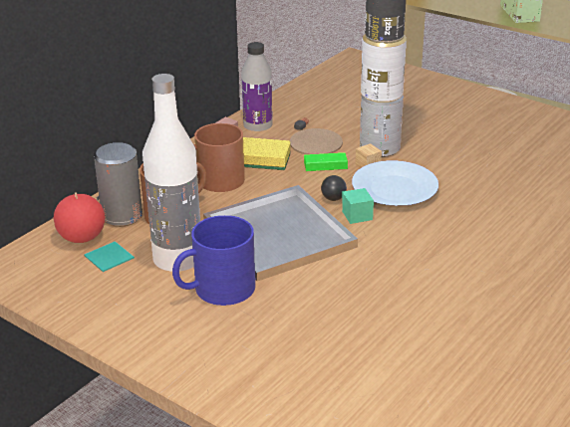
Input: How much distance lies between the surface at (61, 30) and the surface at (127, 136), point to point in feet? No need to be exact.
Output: 1ft
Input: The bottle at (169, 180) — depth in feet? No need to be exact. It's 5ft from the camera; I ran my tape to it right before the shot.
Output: 5ft
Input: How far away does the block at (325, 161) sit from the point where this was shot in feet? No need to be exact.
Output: 6ft
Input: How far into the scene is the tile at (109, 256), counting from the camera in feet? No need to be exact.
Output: 5ft
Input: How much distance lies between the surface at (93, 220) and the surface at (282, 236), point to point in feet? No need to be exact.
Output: 1ft
